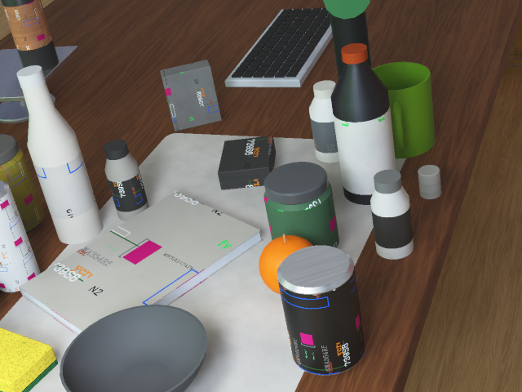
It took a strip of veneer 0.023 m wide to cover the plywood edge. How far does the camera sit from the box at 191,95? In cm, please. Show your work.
Physical span ≈ 7.2 cm
Edge pixels: (167, 100), (214, 89)
Apparent span = √((214 - 167)² + (100 - 89)²) = 48 px
Focal length ≈ 920 px
Distance from the camera = focal length · physical span / apparent span = 920 · 7.2 / 48 = 138.0 cm
